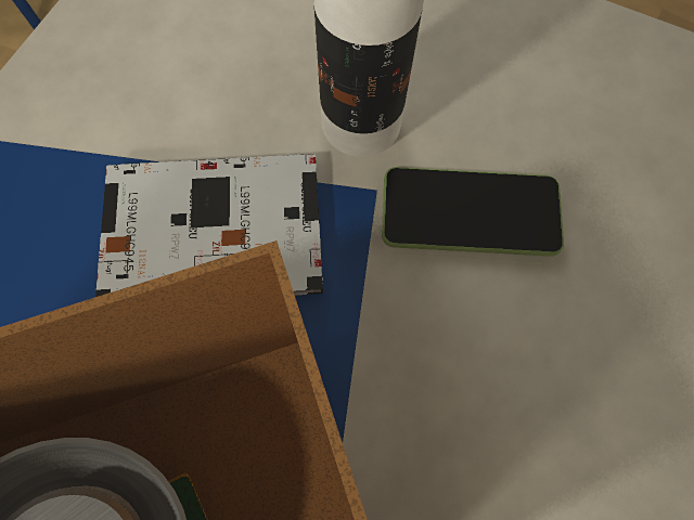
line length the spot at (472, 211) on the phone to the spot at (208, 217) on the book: 231 millimetres.
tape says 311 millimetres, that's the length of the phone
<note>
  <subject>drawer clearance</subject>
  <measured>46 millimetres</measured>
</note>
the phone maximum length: 311 millimetres.
